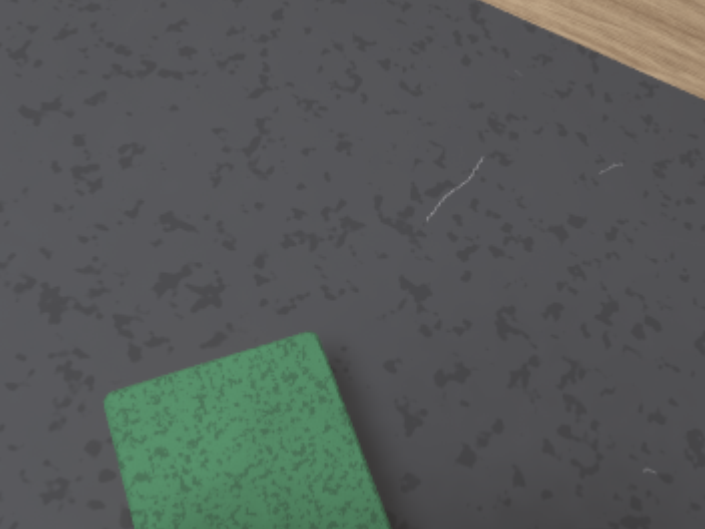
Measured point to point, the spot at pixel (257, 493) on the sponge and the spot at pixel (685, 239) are 8.6 inches apart.
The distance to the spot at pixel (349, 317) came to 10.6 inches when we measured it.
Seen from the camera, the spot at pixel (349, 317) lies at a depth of 10.6 inches.
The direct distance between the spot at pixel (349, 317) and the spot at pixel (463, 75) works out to 5.4 inches.
